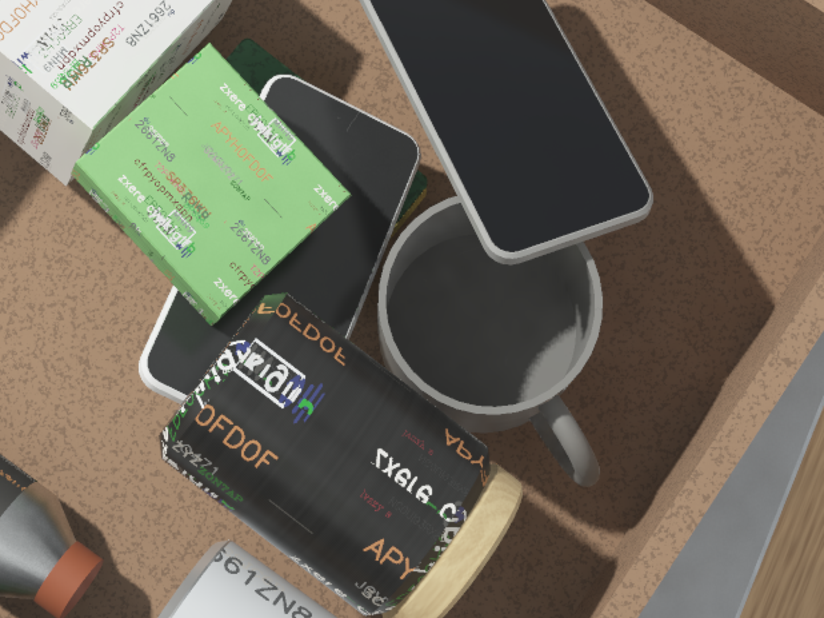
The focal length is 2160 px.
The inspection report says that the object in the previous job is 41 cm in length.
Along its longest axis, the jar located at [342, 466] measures 12.1 cm.
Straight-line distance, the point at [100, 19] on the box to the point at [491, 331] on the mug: 21.9 cm.
